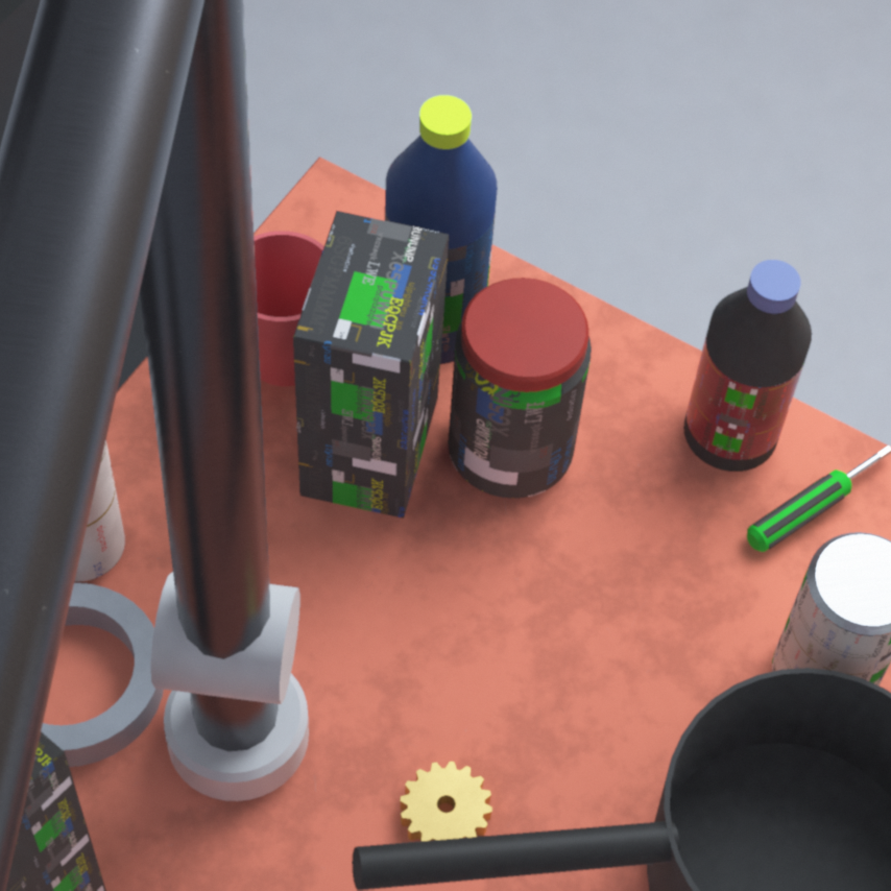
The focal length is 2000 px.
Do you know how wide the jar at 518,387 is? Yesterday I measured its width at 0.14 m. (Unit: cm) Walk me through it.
Real size = 14.0 cm (given)
So the width is 14.0 cm.
